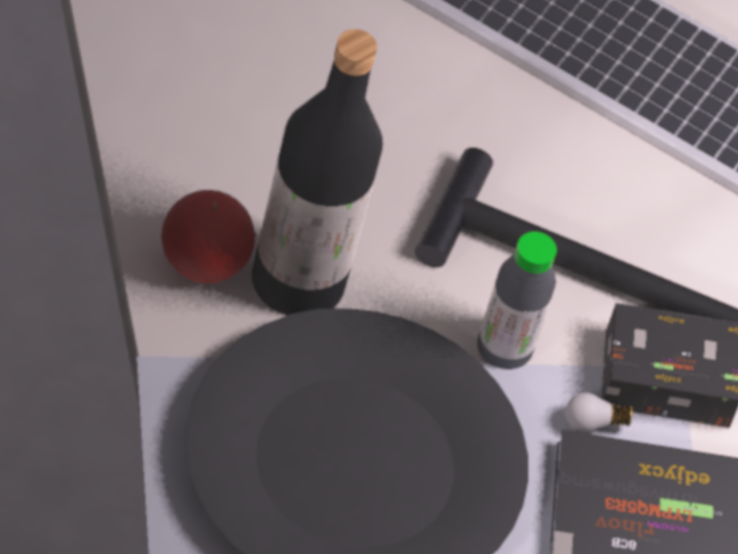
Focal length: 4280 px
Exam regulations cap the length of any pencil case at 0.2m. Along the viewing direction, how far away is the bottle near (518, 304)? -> 3.31m.
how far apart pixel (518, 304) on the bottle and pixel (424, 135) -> 0.25m.
